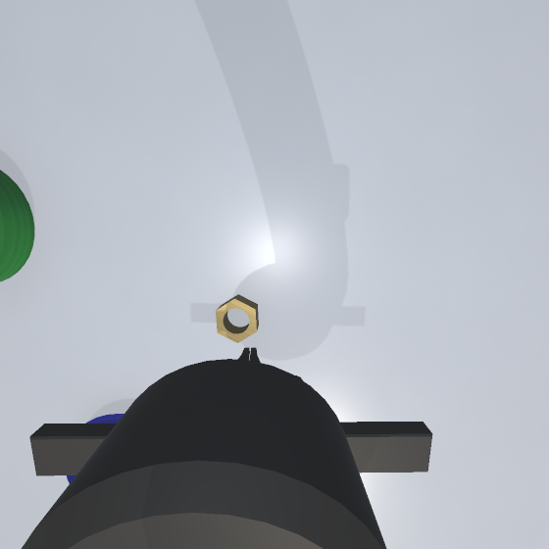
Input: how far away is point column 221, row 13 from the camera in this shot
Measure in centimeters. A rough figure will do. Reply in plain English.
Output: 16 cm from the camera.
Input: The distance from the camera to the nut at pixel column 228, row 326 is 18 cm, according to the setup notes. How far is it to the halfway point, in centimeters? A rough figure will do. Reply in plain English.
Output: That comes to 9 cm.
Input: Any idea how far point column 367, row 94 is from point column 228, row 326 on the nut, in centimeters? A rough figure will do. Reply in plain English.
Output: It comes to 17 cm.
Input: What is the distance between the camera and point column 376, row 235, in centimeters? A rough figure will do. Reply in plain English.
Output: It's 18 cm away.
